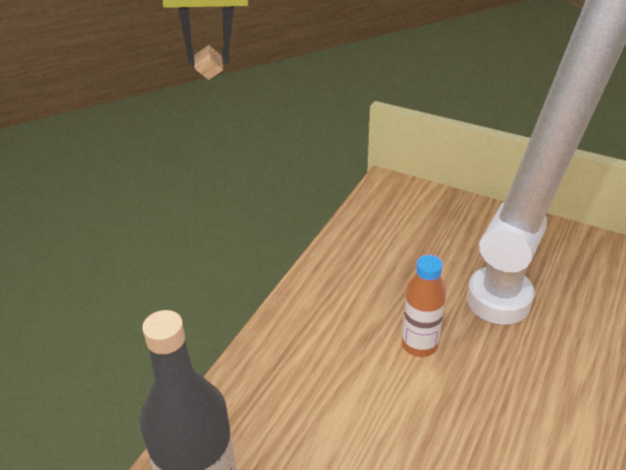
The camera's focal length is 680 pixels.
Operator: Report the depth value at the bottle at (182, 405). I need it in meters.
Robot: ~0.559 meters
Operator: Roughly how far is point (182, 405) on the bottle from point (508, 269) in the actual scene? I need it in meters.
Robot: ~0.474 meters
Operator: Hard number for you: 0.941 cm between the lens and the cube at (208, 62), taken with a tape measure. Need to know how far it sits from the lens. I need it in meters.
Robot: Roughly 0.941 meters. The 0.941 cm figure must have the wrong number or unit.
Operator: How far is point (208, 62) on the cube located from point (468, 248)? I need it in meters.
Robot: ~0.47 meters
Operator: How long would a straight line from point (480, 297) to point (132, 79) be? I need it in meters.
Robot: ~2.438 meters
